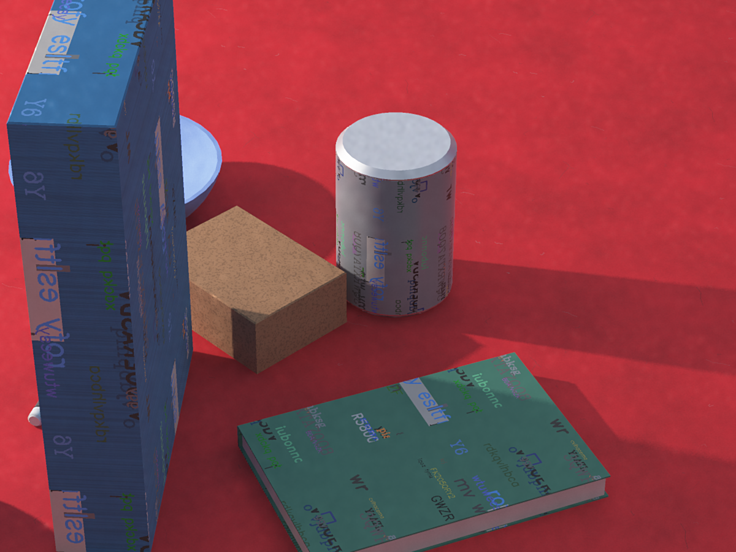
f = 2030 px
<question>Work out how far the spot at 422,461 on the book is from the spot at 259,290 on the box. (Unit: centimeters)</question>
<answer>about 16.3 centimeters</answer>
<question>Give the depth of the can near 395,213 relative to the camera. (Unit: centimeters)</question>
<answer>about 122.4 centimeters</answer>
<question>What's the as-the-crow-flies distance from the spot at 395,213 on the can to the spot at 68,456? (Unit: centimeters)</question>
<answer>about 27.1 centimeters</answer>
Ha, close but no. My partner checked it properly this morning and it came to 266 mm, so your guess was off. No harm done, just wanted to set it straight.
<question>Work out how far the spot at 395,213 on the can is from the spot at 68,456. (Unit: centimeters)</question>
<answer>26.6 centimeters</answer>
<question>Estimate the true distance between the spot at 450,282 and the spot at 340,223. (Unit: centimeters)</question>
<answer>about 8.3 centimeters</answer>
